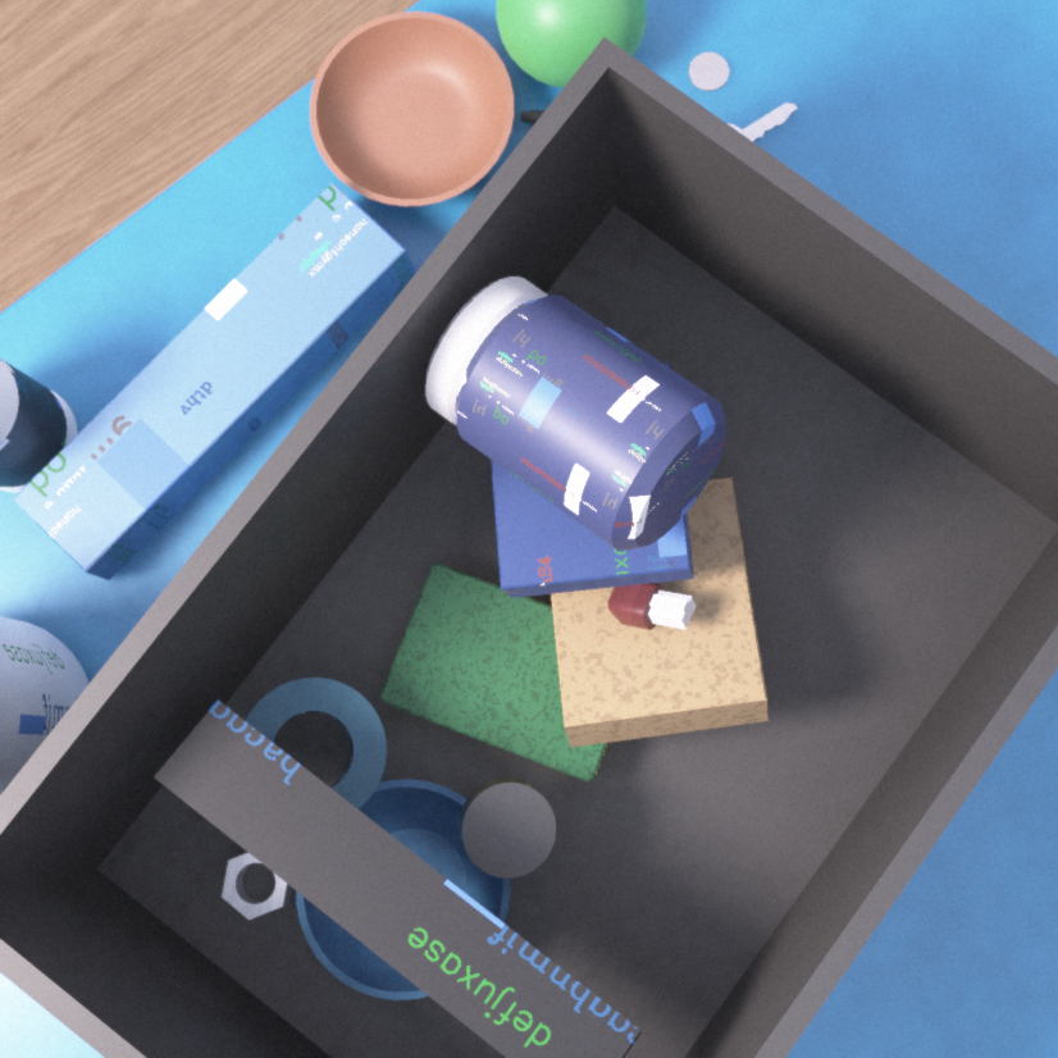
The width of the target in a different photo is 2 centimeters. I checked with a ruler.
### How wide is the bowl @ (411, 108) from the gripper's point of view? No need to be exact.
Approximately 9 centimeters

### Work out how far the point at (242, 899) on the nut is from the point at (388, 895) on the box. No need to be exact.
Approximately 13 centimeters

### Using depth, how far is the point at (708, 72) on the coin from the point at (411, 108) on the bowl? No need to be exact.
Approximately 14 centimeters

